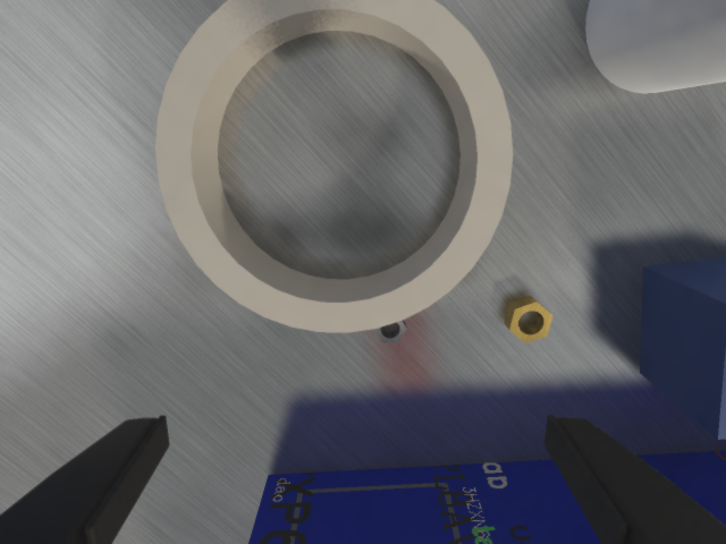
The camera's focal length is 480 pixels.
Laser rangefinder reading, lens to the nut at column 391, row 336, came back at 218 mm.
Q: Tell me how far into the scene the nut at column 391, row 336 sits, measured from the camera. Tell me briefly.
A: The depth of the nut at column 391, row 336 is 218 mm.
